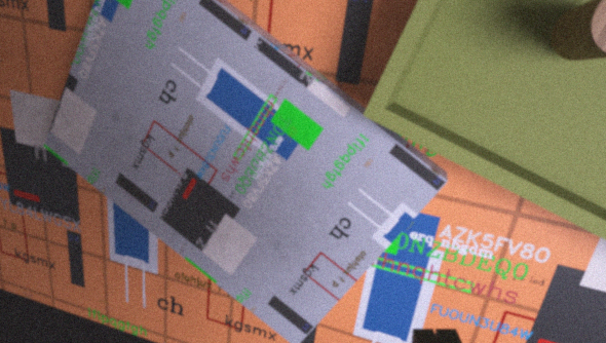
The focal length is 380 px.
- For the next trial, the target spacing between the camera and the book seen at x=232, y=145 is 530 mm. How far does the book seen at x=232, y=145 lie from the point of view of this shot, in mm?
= 220
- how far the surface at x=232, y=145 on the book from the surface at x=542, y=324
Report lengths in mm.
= 204
